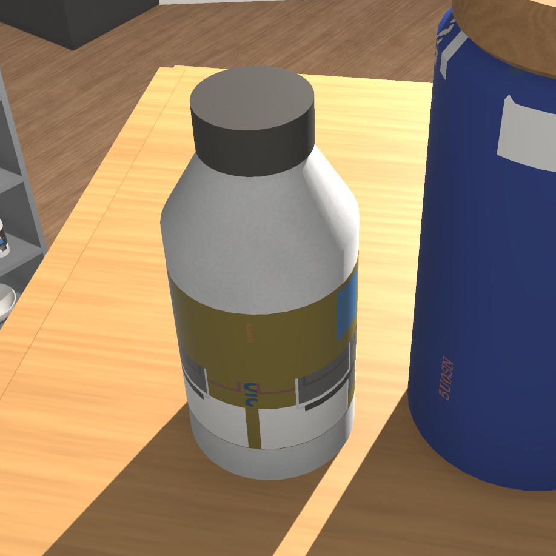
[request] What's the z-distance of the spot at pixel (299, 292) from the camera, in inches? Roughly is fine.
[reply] About 9 inches
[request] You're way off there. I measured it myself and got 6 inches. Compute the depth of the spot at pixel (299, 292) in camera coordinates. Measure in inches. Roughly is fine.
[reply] 6 inches
